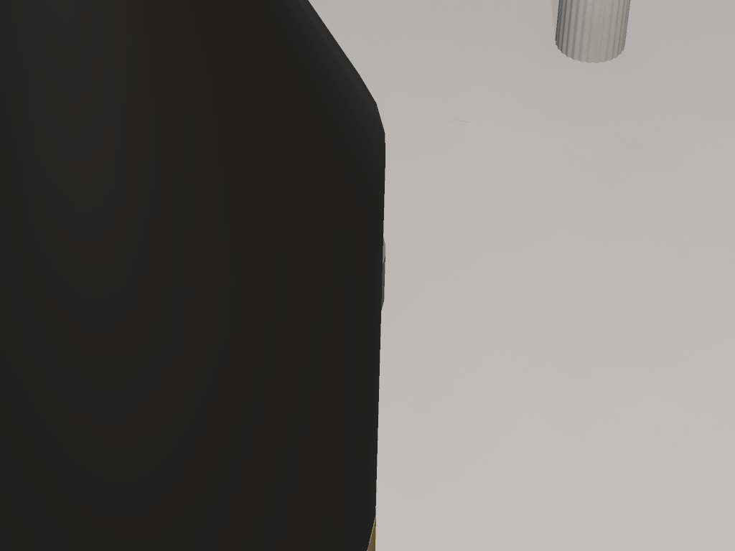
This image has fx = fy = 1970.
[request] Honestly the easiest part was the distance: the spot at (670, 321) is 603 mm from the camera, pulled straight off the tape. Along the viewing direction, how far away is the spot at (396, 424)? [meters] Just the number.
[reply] 0.569
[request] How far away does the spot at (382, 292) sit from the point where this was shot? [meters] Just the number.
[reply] 0.602
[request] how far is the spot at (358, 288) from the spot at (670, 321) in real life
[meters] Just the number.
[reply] 0.332
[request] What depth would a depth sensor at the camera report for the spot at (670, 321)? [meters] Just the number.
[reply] 0.603
